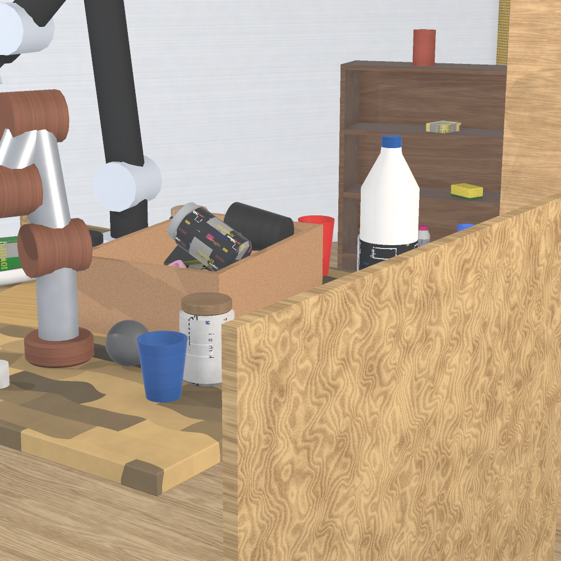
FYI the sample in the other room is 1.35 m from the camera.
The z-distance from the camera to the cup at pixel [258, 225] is 2.04 m.
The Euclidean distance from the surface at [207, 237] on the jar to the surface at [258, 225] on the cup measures 0.19 m.
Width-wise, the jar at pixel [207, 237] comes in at 0.07 m.
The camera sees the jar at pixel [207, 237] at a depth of 1.86 m.
